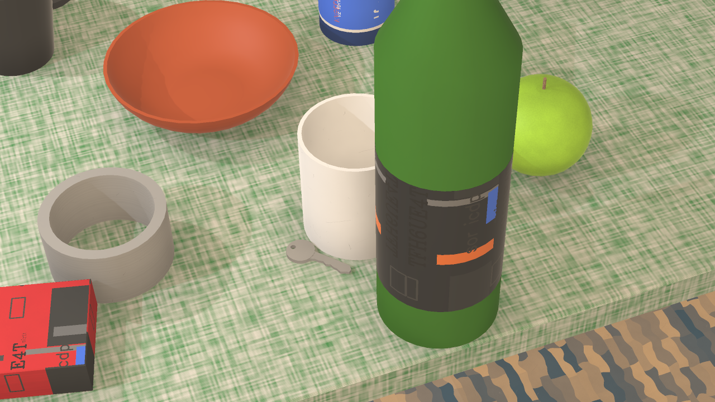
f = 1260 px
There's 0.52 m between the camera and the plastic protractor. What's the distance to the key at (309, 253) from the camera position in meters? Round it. That's 0.94 m.
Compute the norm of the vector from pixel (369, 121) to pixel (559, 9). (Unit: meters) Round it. I'd say 0.29 m.
